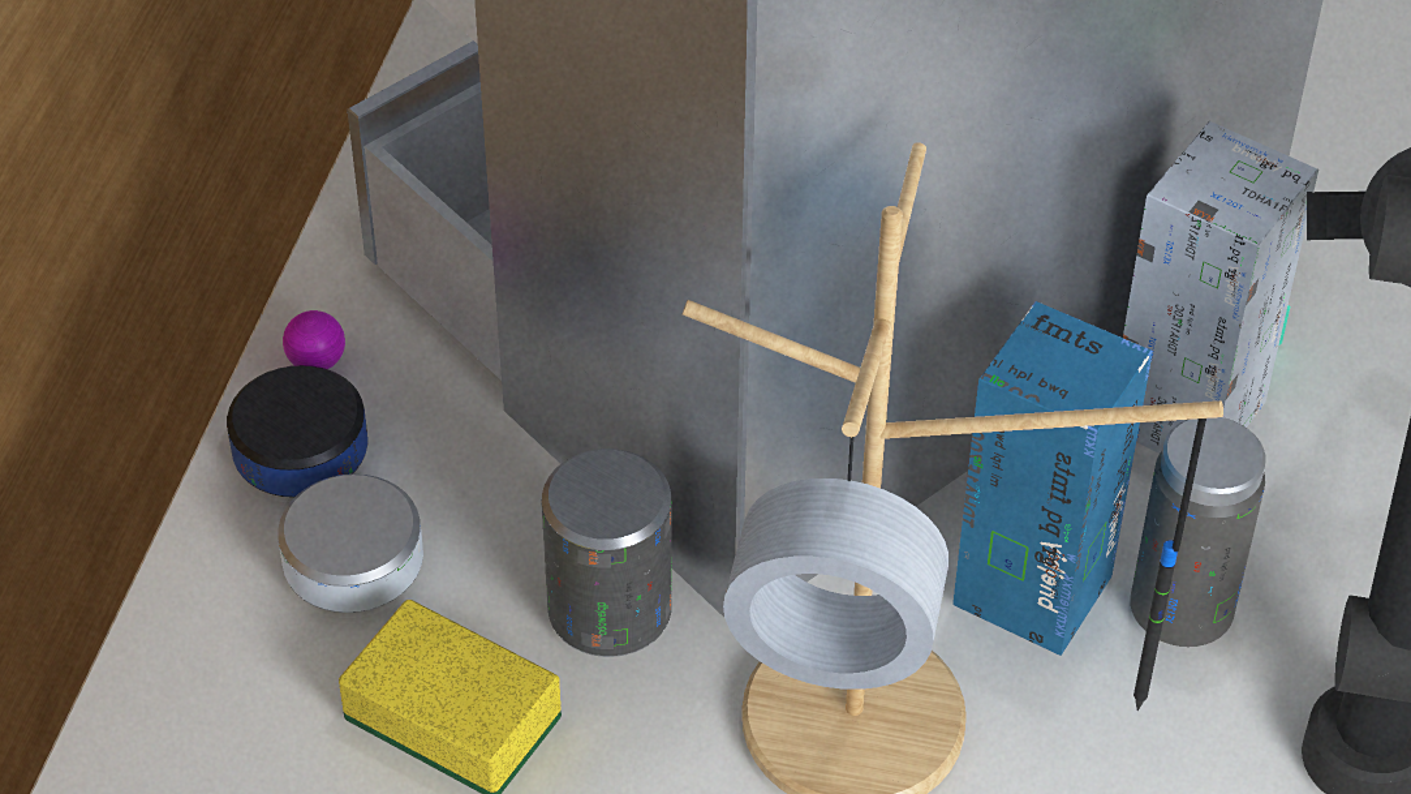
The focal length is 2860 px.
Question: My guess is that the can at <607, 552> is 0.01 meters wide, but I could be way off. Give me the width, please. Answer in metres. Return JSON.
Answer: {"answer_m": 0.07}

